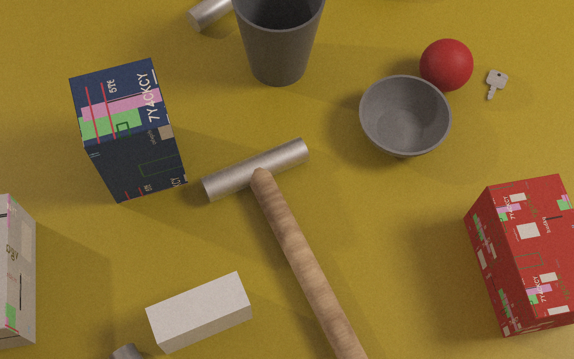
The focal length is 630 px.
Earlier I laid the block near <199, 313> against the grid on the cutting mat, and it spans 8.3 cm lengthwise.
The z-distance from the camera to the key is 69.2 cm.
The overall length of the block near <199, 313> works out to 8.3 cm.
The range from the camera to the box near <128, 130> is 52.6 cm.
